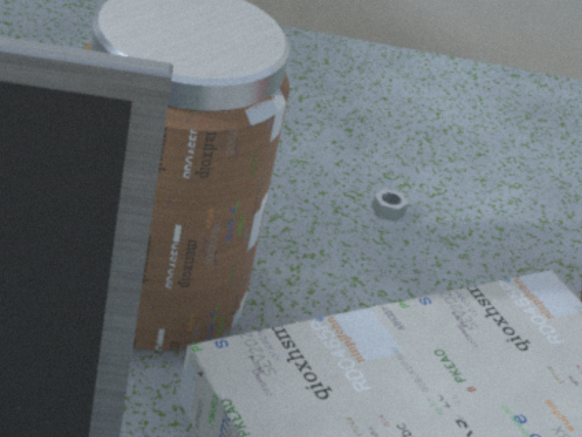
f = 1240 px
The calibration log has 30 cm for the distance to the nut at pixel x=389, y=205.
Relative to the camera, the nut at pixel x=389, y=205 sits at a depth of 30 cm.
